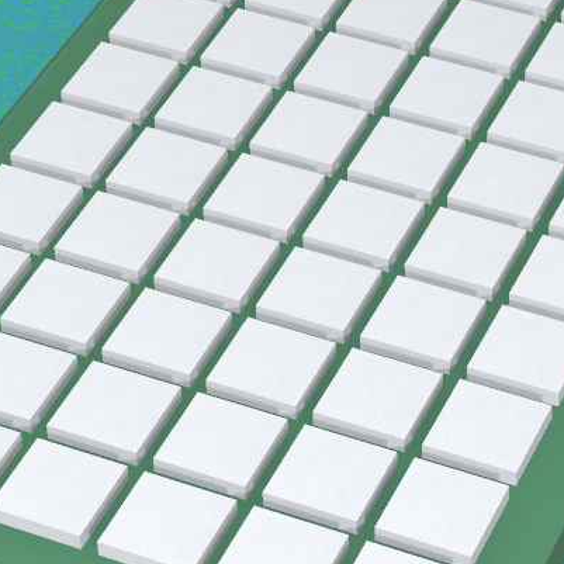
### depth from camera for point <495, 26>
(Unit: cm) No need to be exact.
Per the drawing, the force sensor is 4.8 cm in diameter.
53

